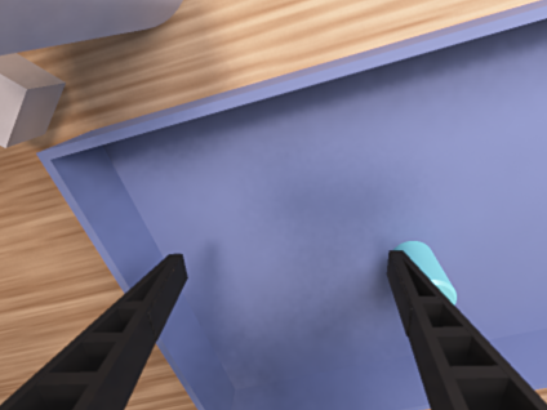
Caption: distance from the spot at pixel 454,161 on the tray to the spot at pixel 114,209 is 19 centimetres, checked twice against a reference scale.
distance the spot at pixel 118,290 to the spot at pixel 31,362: 11 centimetres
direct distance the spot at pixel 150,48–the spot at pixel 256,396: 25 centimetres
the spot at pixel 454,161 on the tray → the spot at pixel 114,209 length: 19 centimetres
